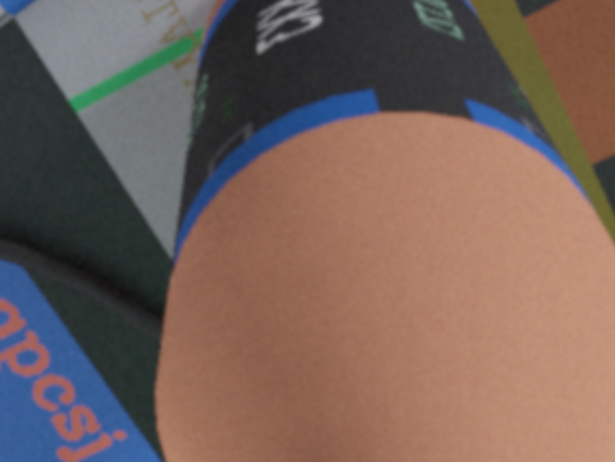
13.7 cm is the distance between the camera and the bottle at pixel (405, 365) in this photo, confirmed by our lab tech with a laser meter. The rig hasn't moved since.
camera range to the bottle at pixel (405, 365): 13.7 cm.
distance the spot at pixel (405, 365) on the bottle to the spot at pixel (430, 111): 4.9 cm.
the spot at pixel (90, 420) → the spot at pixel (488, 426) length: 22.6 cm.
